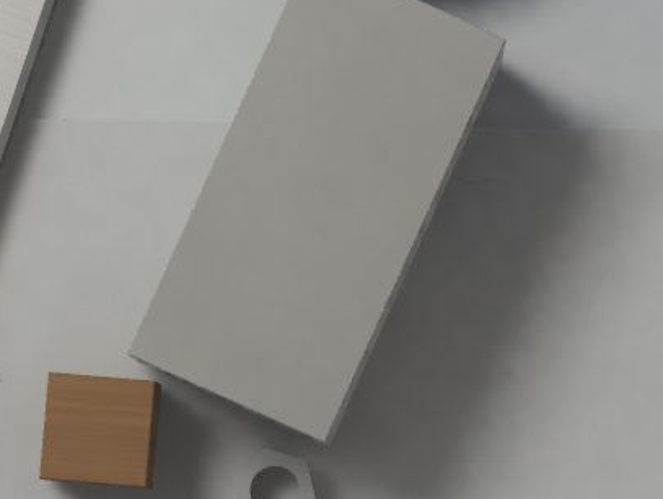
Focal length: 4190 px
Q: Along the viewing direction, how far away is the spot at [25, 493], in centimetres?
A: It's roughly 107.8 cm from the lens.
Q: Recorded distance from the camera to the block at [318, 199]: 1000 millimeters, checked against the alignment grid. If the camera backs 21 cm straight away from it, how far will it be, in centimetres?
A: Going by the figure you gave, it's 121 cm.
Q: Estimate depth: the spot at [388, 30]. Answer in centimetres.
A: It's 100.3 cm away.
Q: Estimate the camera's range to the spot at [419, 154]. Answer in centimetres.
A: The depth is 100 cm.
